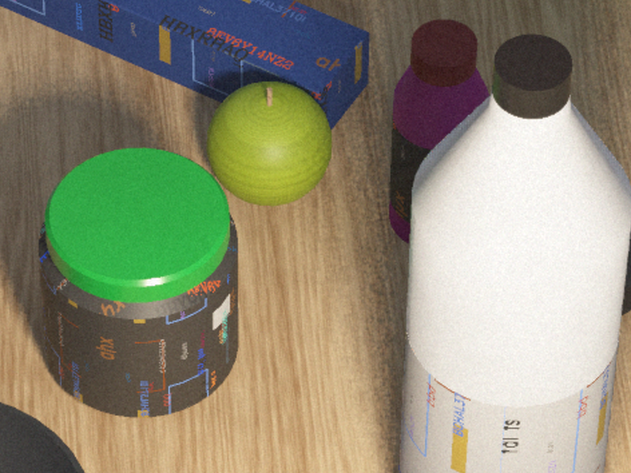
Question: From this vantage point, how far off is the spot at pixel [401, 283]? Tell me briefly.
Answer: Its depth is about 182 cm.

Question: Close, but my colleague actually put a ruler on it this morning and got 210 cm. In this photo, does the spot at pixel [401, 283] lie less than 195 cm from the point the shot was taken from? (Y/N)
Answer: N

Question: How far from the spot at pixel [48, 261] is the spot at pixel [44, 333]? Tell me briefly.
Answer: It comes to 7 cm.

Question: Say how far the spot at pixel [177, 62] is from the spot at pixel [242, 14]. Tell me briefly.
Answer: I get 5 cm.

